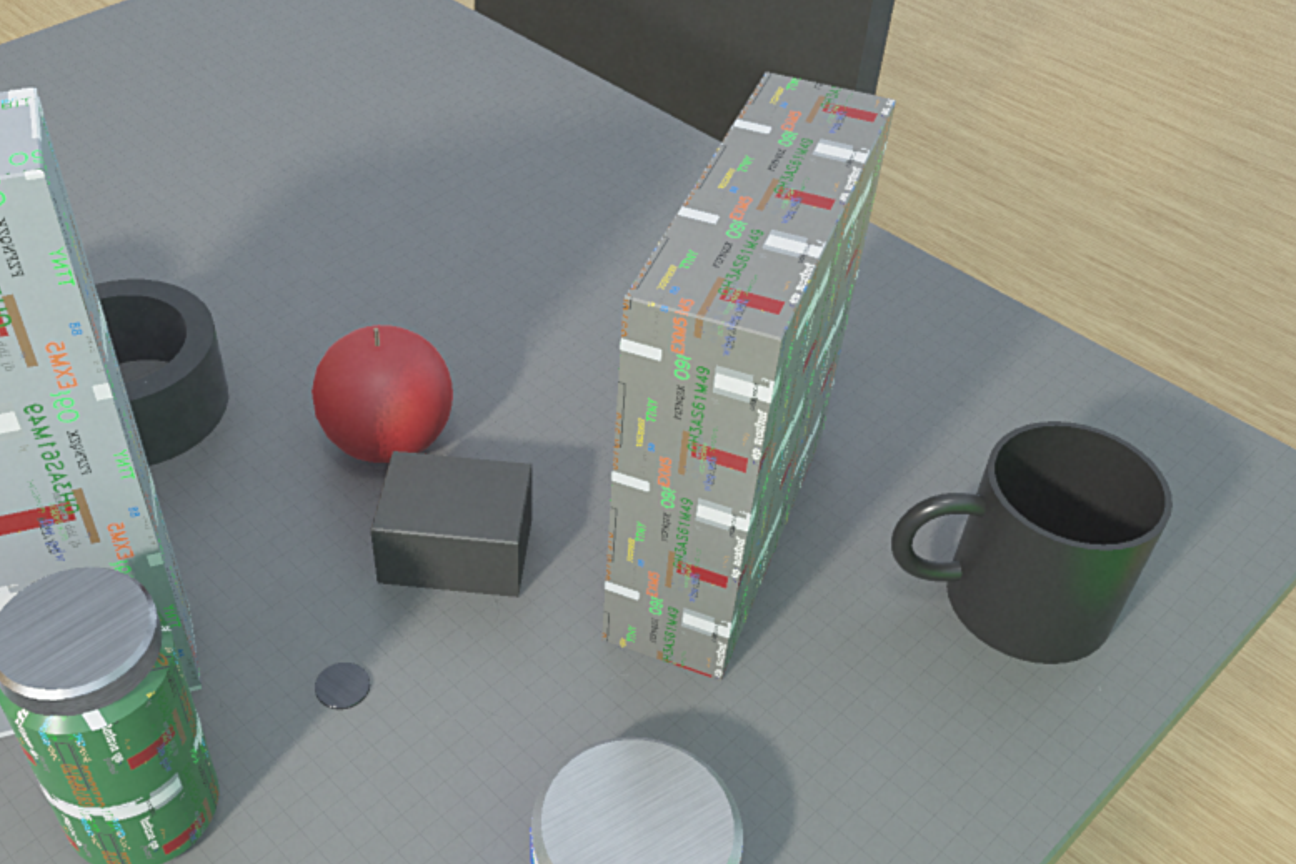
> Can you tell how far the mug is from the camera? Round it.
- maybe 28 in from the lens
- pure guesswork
23 in
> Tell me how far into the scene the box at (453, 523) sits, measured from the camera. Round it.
25 in
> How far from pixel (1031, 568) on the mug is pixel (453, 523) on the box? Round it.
10 in
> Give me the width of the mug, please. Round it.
4 in
